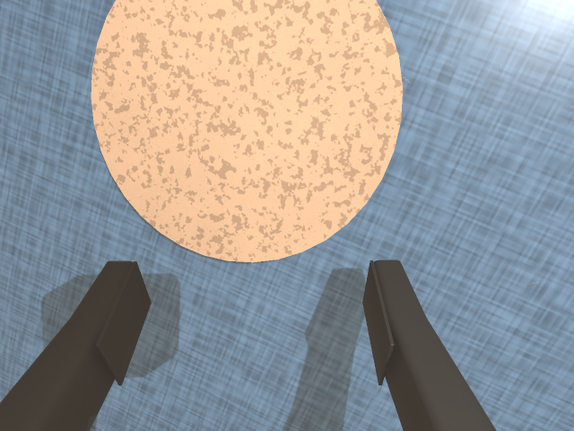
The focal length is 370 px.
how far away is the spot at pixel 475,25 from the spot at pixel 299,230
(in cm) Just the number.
7.9
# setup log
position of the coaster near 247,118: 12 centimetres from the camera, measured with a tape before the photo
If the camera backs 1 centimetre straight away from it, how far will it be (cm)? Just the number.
13
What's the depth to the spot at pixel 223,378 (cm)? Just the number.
14.7
